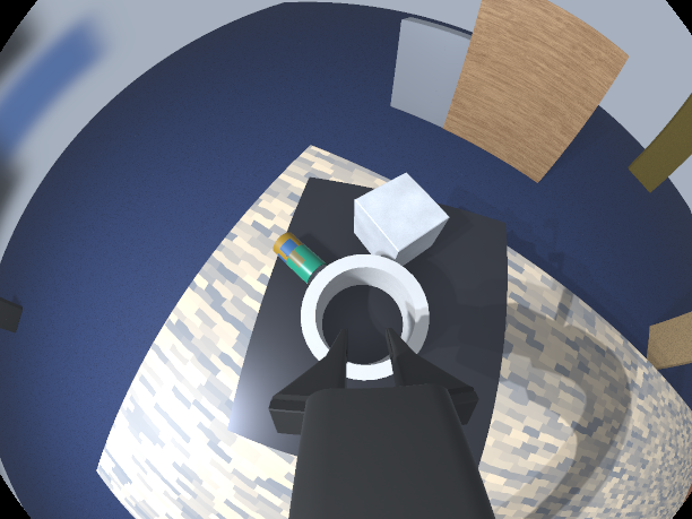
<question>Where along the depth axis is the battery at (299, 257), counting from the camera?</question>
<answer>9 in</answer>
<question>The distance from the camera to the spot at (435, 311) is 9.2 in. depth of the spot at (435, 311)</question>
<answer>9.2 in</answer>
